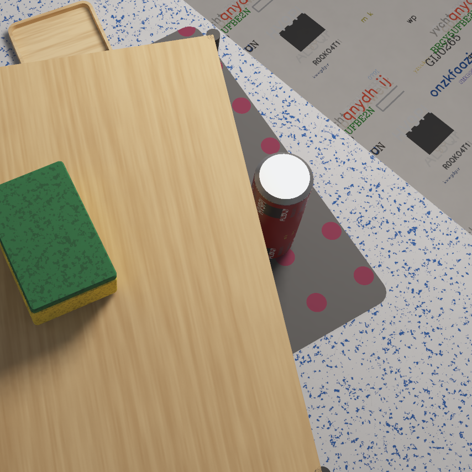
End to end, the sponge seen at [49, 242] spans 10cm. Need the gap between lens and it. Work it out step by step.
True size = 10.0 cm (from the question)
Edges: (21, 176), (79, 307)
Size in pixels = sqrt((79 - 21)^2 + (307 - 176)^2) = 143 px
Focal length ≈ 1080 px
Distance = focal length * true size / size in pixels = 1080 * 10.0 / 143 = 75.5 cm
